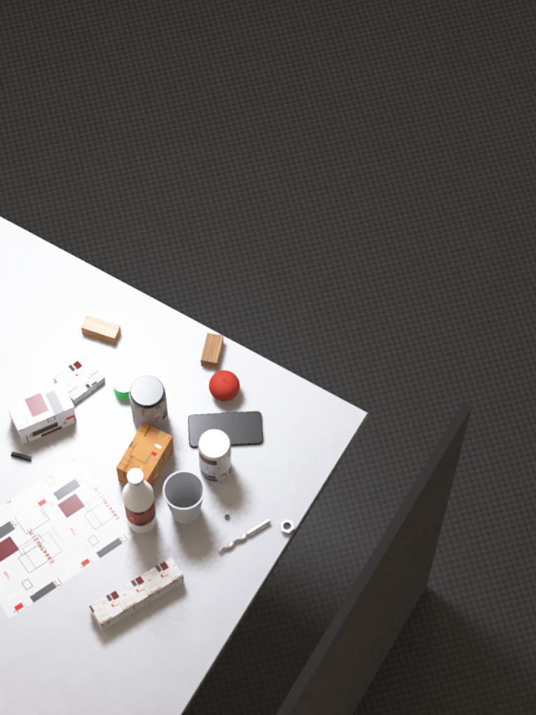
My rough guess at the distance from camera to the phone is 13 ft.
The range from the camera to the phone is 12.9 ft.
